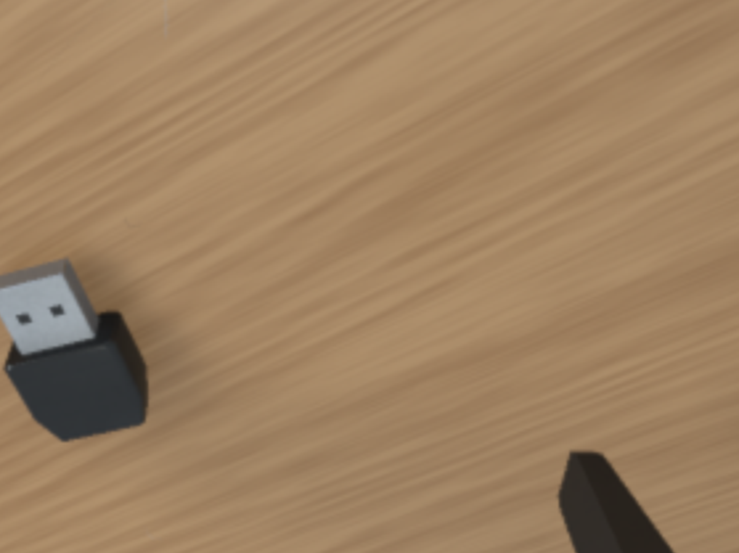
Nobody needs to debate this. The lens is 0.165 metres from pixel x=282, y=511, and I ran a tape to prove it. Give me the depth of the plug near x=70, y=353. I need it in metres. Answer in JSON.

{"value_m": 0.13}

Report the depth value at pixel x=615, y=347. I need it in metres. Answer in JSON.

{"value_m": 0.149}

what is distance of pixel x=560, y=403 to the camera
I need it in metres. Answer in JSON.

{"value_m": 0.155}

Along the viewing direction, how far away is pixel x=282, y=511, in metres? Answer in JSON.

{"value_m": 0.165}

